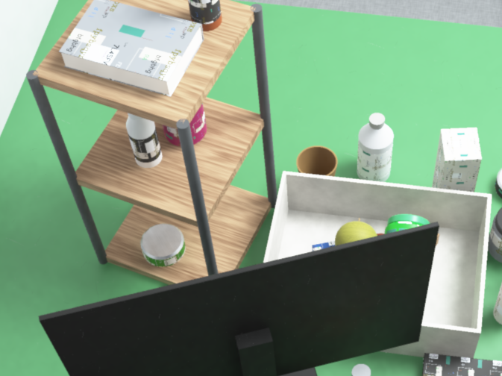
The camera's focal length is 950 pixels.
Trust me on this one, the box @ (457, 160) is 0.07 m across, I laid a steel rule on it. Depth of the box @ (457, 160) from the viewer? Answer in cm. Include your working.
True size ≈ 7.0 cm (as stated)
Edges: (437, 155), (481, 161)
Size in pixels = sqrt((481 - 437)^2 + (161 - 155)^2) = 44 px
Depth = focal length * true size / size in pixels = 950 * 7.0 / 44 = 151.1 cm
